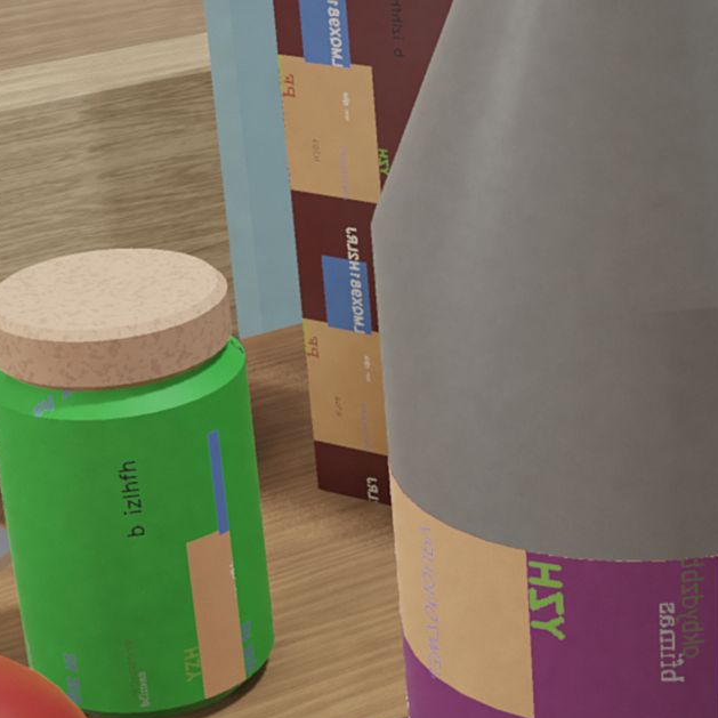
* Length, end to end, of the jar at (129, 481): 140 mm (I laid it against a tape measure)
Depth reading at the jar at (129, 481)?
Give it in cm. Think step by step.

Physical span: about 14.0 cm, as given
Edge pixels: (96, 251), (167, 716)
Apparent span = sqrt((167 - 96)^2 + (716 - 251)^2) = 470 px
Focal length: about 2280 px
Depth = focal length * physical span / apparent span = 2280 * 14.0 / 470 = 67.9 cm
